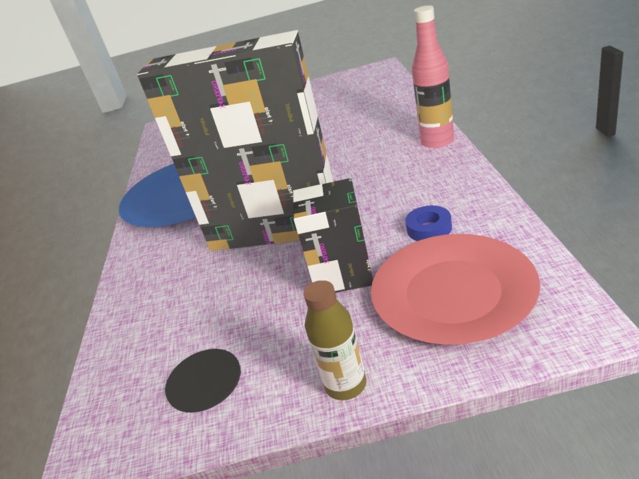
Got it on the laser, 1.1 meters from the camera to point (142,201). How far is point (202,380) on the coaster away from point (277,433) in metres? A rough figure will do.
~0.13 meters.
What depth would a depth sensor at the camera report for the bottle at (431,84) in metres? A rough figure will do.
~0.97 meters.
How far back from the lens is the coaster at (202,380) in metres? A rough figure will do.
~0.69 meters.
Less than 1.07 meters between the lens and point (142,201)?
No.
